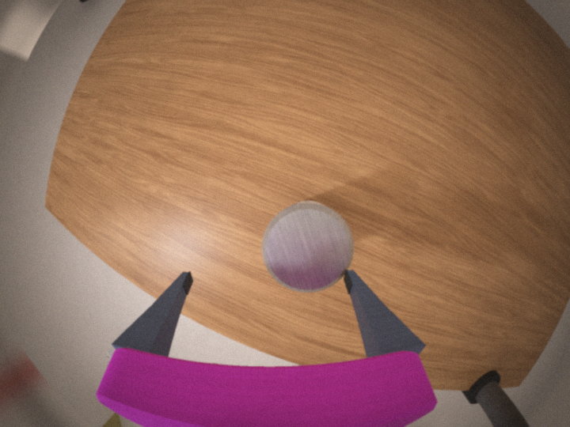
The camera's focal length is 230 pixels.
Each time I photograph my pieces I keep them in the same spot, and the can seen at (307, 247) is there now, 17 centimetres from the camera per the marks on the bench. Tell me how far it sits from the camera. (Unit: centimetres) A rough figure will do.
17 centimetres
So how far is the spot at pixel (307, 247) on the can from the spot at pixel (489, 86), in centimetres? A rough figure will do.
45 centimetres
